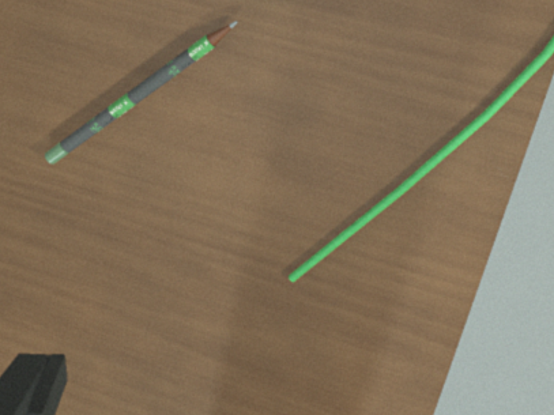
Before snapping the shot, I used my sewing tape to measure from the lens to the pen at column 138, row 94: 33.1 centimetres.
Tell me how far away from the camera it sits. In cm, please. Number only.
33.1
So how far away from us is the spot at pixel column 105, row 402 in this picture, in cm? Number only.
38.8
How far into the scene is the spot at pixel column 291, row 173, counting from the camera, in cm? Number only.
33.3
